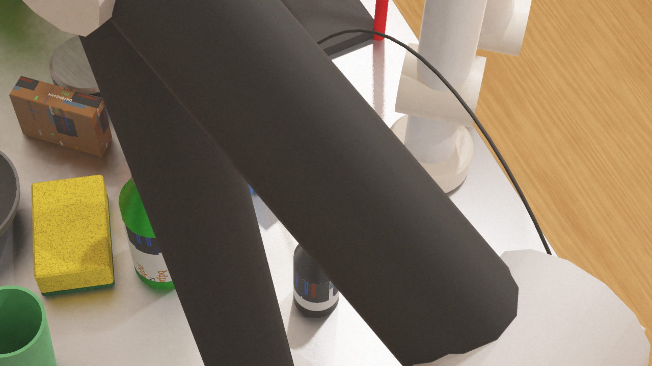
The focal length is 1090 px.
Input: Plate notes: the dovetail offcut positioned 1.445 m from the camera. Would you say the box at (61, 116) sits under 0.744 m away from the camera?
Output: No
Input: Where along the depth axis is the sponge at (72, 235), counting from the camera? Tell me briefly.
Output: Around 1.053 m.
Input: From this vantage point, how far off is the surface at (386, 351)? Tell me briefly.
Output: Around 1.038 m.
